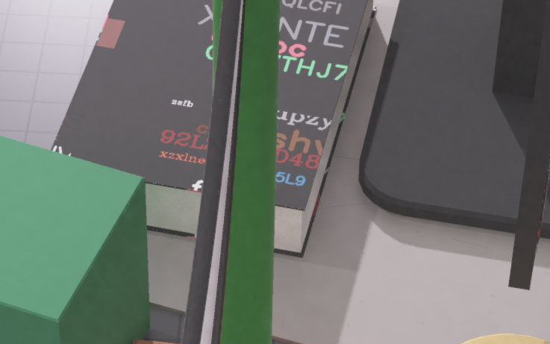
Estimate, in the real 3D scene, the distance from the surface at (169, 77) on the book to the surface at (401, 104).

Roughly 4.4 inches in a straight line.

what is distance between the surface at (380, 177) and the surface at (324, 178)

It's about 1.1 inches.

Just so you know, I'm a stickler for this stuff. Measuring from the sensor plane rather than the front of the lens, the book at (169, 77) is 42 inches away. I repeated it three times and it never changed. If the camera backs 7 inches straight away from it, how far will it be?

It works out to 49 inches.

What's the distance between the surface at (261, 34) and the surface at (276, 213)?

10.9 inches

